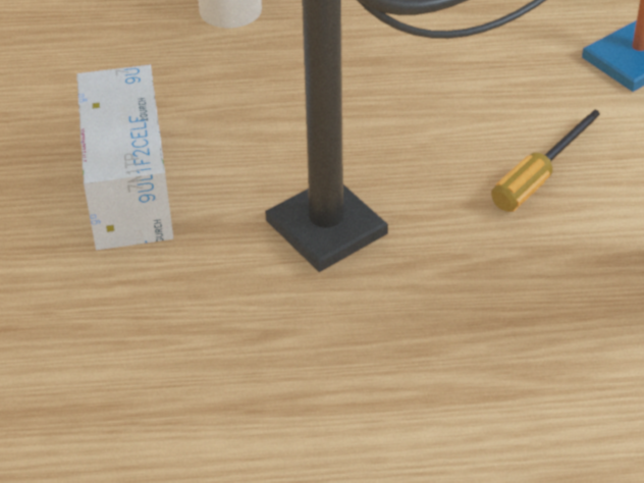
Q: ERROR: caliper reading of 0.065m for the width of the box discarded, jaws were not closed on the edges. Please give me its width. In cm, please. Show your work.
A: Distance from the camera ≈ 101.1 cm
Opposite edges: (83, 162), (161, 152)
Span in pixels = sqrt((161 - 83)^2 + (162 - 152)^2) = 79 px
Focal length ≈ 1330 px
Actual span = distance from the camera * span in pixels / focal length = 101.1 * 79 / 1330 = 6.0 cm
